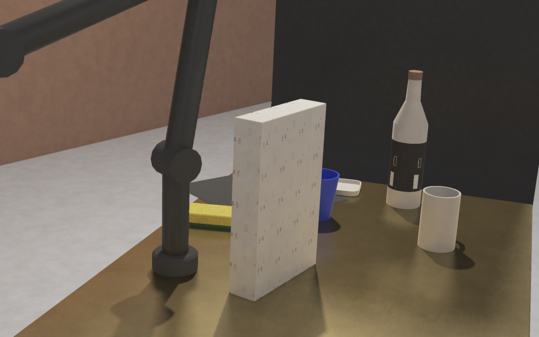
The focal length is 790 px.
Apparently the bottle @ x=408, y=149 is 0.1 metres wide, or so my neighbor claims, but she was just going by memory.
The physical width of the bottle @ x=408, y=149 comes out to 0.07 metres.
